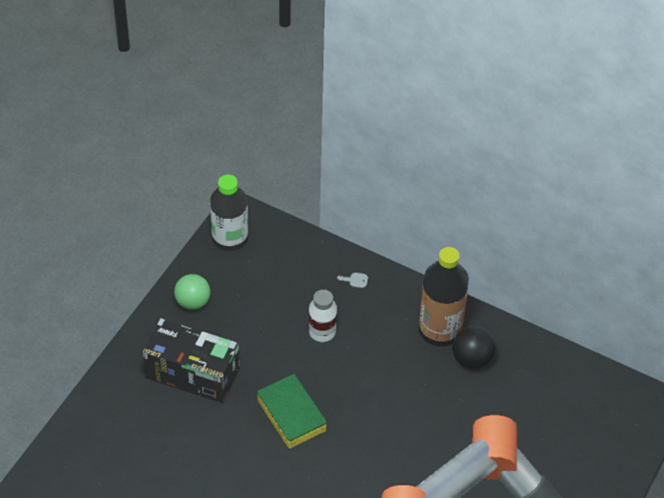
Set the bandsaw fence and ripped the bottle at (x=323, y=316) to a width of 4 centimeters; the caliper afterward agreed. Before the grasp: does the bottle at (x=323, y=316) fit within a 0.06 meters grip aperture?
Yep
